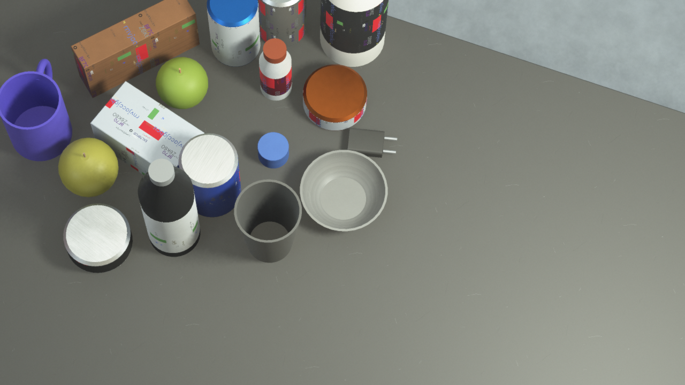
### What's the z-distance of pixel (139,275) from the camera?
It's roughly 2 m from the lens.

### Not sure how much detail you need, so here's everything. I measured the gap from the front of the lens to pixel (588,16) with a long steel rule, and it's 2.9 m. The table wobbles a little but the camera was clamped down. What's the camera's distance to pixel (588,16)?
According to the information above, 2.9 m.

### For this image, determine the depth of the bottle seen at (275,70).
1.89 m from the camera.

